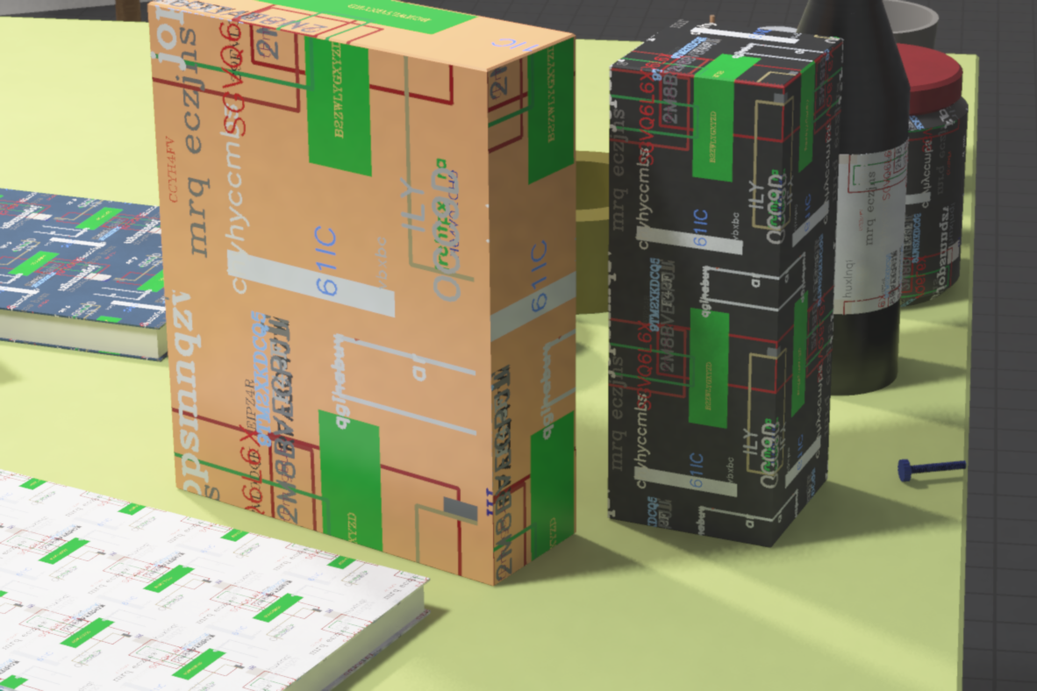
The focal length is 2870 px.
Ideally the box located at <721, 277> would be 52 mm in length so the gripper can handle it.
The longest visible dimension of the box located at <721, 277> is 206 mm.
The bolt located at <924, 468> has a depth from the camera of 1213 mm.
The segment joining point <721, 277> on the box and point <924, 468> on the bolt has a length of 152 mm.
